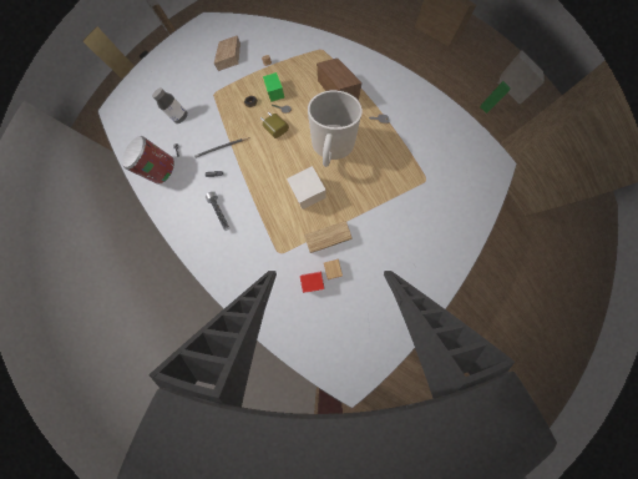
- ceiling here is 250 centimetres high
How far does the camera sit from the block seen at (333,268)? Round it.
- 33 centimetres.
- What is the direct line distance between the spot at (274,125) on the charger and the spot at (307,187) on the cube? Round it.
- 15 centimetres.
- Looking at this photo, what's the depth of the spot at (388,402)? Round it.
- 93 centimetres.
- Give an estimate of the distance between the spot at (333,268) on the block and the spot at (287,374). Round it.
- 42 centimetres.
